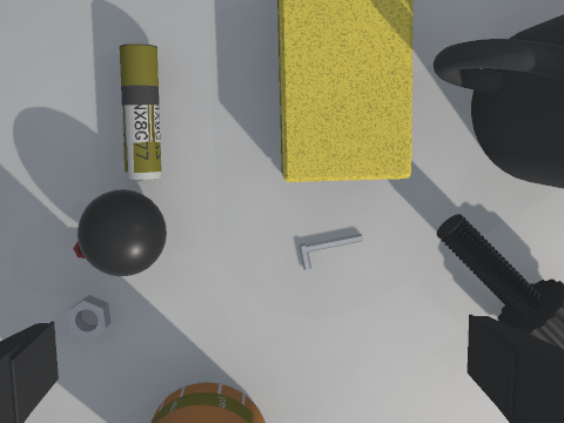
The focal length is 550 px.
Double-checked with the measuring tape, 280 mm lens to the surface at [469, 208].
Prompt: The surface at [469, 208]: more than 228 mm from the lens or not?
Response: yes

